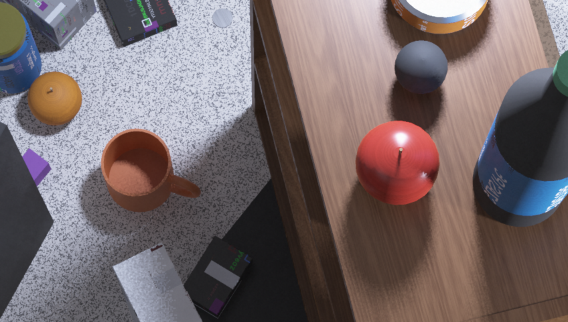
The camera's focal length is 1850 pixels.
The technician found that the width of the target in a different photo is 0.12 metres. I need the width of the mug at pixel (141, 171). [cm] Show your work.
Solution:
Depth ~ 206.5 cm
Opposite edges: (113, 199), (170, 155)
Size in pixels = sqrt((170 - 113)**2 + (199 - 155)**2) = 72 px
True size = depth * size in pixels / focal length = 206.5 * 72 / 1850 = 8.0 cm
